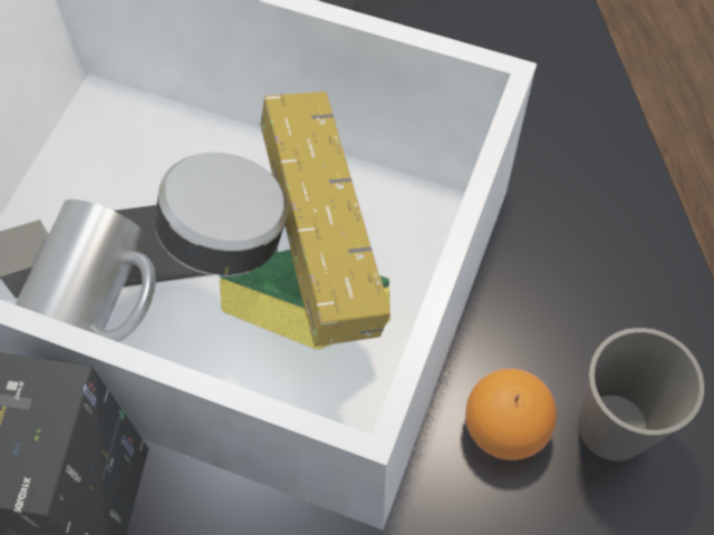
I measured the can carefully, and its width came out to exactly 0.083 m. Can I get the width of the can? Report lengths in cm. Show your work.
Physical size = 8.3 cm (as stated)
There's nothing to calculate: the width is 8.3 cm.
